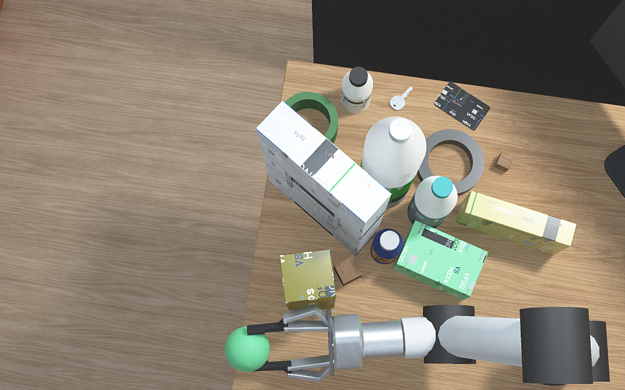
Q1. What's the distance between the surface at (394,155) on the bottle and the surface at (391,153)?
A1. roughly 5 mm

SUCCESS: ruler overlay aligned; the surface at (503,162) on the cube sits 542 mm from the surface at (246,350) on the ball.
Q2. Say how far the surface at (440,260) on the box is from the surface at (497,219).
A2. It comes to 110 mm.

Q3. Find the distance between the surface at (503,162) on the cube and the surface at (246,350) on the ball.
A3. According to the information above, 542 mm.

